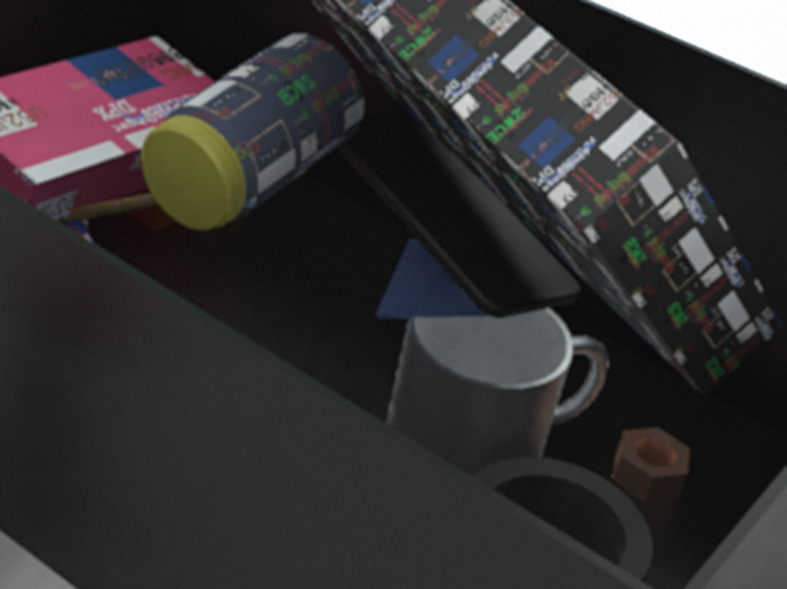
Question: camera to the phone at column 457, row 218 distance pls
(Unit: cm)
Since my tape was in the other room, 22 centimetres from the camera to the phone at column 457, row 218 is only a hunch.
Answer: Depth: 89.2 centimetres.

